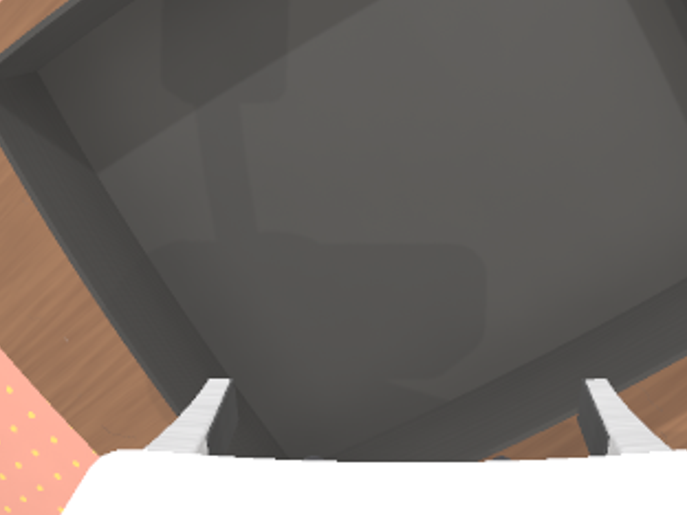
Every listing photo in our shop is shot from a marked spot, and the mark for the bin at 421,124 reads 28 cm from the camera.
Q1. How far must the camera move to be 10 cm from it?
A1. 18 cm

